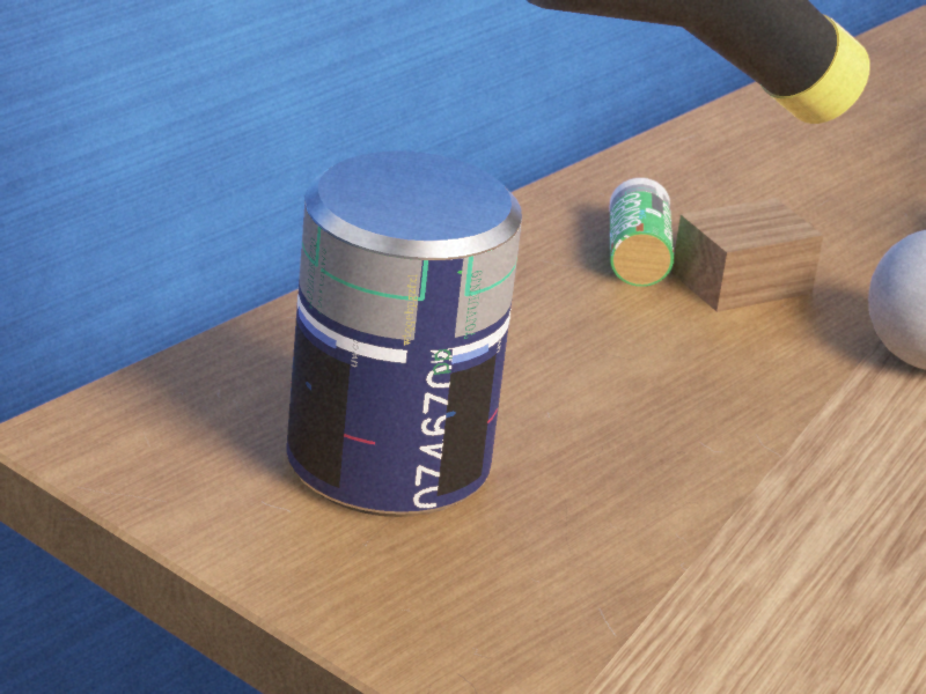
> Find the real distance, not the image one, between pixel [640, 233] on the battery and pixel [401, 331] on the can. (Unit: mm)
It comes to 218 mm.
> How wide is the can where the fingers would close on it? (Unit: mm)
73 mm or so.
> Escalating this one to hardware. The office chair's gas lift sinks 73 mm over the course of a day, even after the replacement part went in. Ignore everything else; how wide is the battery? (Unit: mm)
Close to 25 mm.
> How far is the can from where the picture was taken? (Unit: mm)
That's 820 mm.
